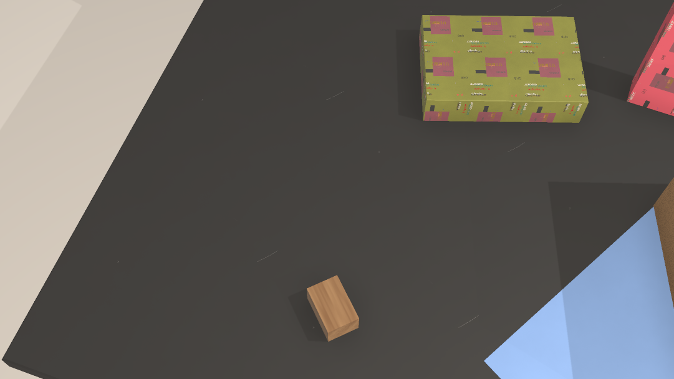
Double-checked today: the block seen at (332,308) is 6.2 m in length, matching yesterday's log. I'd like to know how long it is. I think there's been a mix-up: it looks like 6.2 cm, not 6.2 m.
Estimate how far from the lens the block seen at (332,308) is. It's 90.3 cm away.
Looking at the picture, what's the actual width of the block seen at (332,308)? 4 cm wide.
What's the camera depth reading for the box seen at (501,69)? The camera is 104.8 cm from the box seen at (501,69).
